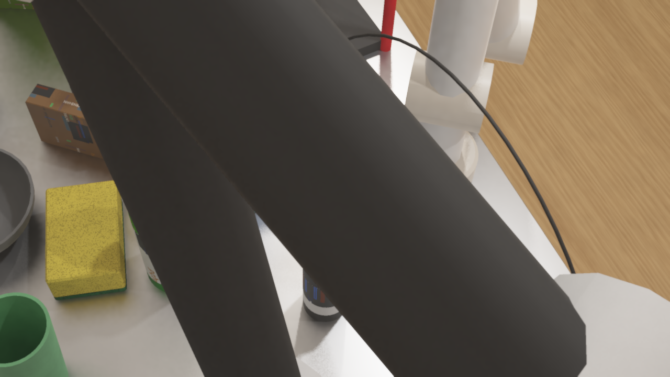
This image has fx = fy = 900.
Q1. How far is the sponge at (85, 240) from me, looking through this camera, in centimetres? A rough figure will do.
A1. 88 centimeters

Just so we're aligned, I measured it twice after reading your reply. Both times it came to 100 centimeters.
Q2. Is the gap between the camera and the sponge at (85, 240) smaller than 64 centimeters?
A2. nope

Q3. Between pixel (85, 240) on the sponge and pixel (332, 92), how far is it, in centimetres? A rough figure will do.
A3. 73 centimeters

